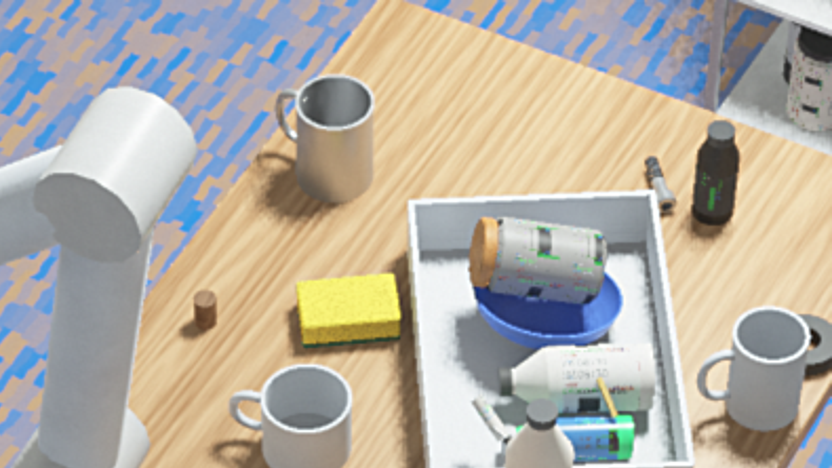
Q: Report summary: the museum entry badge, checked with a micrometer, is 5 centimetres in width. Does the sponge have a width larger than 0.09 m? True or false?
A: false
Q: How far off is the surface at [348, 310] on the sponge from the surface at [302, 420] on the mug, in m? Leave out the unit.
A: 0.14
